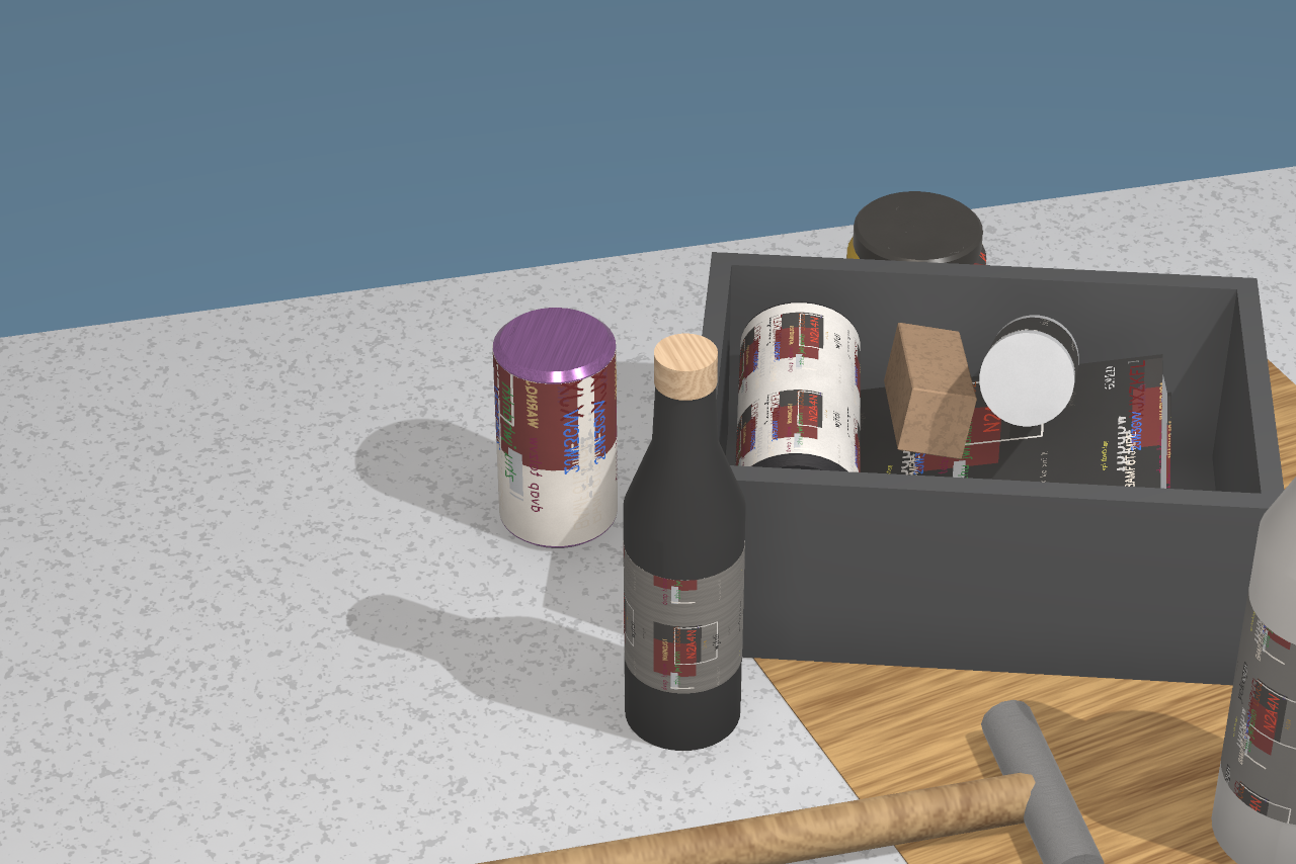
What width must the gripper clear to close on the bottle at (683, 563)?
That'd be about 6 cm.
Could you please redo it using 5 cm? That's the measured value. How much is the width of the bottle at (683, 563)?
5 cm wide.
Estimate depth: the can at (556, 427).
Depth: 136 cm.
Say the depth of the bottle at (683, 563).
124 cm.
